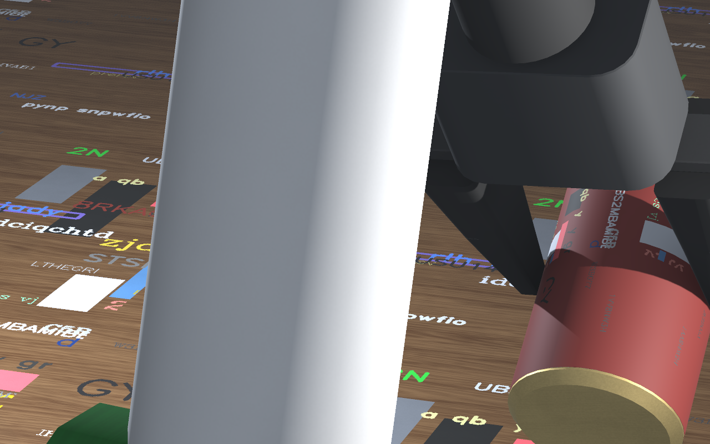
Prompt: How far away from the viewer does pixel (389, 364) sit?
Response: 91.5 cm

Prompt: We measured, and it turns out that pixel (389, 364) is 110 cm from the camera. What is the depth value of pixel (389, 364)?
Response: 110 cm

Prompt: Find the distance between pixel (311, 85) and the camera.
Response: 106.2 cm

